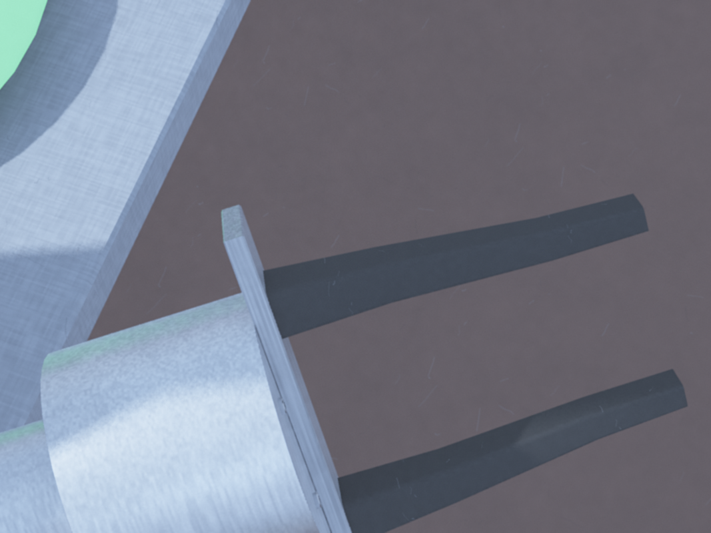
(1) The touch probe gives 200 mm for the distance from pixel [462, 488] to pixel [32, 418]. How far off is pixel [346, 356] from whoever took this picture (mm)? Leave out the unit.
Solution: 1460
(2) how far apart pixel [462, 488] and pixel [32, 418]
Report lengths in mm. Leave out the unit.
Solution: 200
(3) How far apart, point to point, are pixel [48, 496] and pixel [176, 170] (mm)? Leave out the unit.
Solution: 1176
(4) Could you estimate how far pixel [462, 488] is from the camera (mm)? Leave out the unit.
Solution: 416
